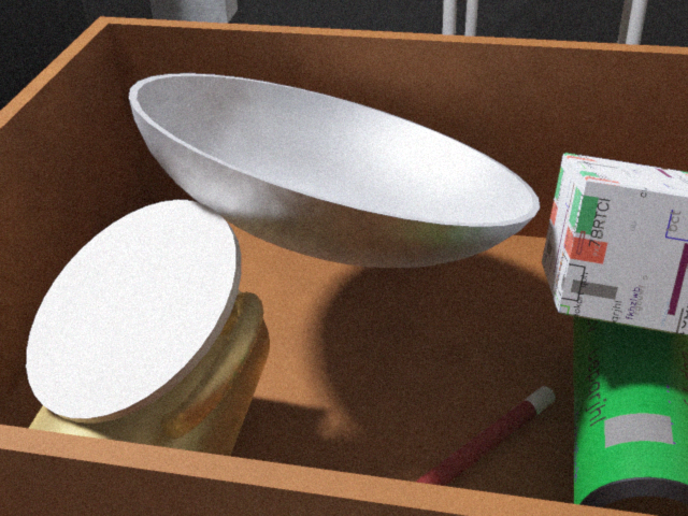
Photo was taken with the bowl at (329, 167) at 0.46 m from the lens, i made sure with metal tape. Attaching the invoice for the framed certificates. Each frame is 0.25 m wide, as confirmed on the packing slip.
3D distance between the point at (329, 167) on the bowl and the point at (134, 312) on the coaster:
0.161 m
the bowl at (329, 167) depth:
0.46 m
